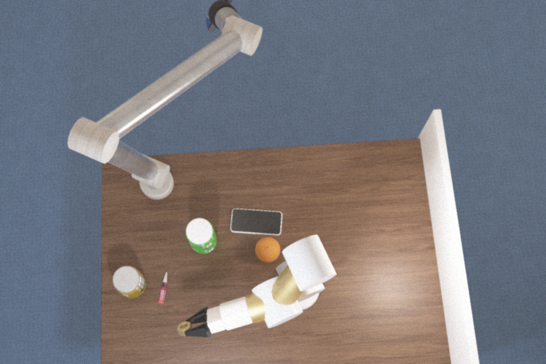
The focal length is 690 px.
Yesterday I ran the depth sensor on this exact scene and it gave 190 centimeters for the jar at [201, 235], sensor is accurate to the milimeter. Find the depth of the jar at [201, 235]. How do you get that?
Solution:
Depth = 190.0 cm (as stated)
There's nothing to calculate: the depth is 190.0 cm.
